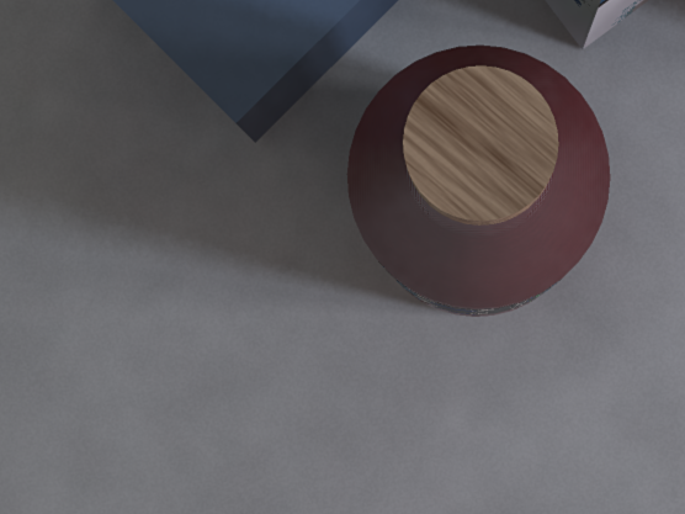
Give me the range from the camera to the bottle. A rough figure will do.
51 cm.
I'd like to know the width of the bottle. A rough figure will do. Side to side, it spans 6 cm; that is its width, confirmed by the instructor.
6 cm.
